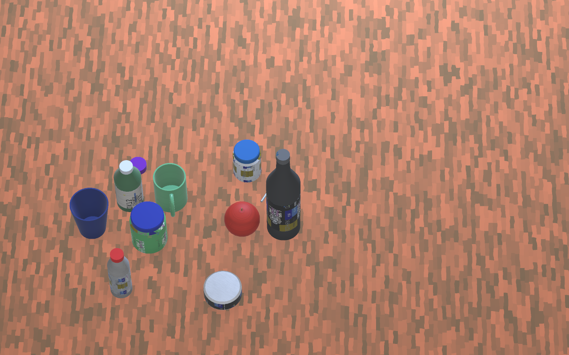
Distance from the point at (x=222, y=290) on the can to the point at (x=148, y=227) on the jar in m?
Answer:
0.22
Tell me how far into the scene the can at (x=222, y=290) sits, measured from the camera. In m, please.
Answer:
4.95
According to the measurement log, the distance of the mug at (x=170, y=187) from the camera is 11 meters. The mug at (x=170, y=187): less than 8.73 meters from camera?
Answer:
No
